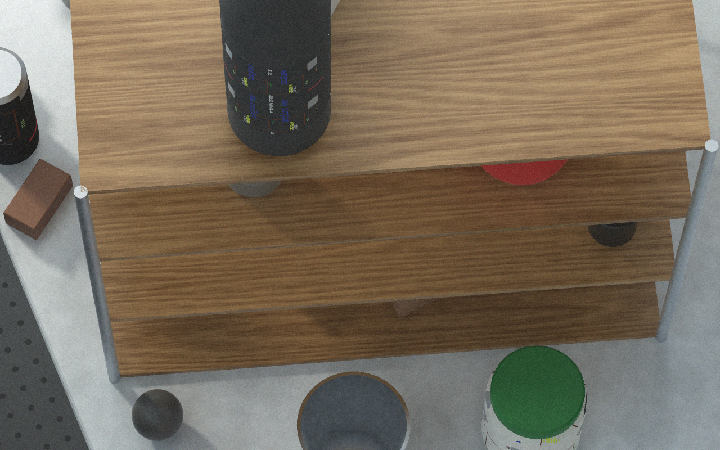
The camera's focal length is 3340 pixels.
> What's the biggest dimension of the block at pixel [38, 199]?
around 0.06 meters
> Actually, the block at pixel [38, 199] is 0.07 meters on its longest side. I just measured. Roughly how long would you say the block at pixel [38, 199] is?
0.07 meters
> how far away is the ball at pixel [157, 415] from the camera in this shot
around 3.08 meters
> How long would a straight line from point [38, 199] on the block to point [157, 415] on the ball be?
around 0.25 meters
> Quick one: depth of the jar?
around 3.01 meters
